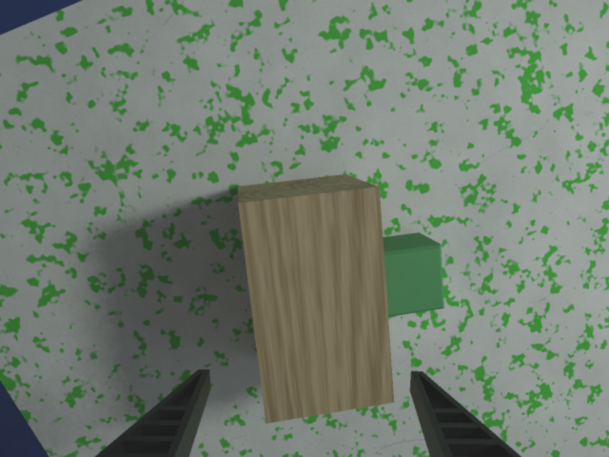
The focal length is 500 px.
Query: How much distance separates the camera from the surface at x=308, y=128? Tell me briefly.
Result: Looks like 243 mm.
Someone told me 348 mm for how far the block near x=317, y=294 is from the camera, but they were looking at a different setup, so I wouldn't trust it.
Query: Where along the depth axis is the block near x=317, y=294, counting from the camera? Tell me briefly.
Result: Depth: 194 mm.
